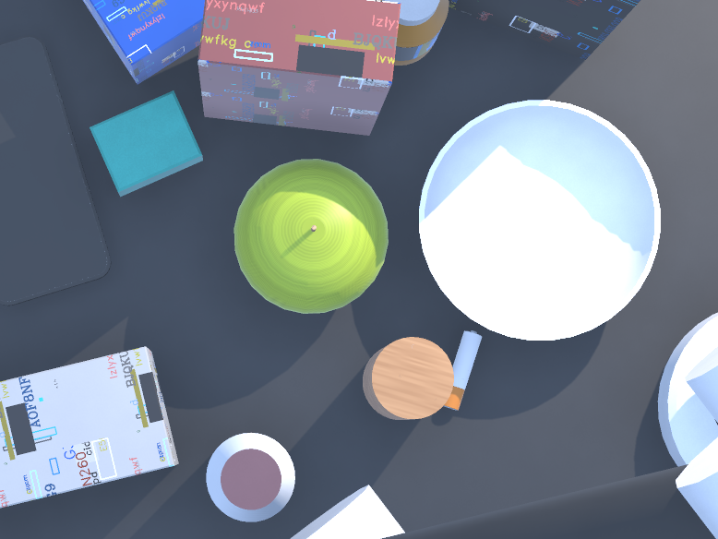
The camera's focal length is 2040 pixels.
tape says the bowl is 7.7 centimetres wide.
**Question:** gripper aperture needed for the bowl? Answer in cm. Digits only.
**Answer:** 7.7

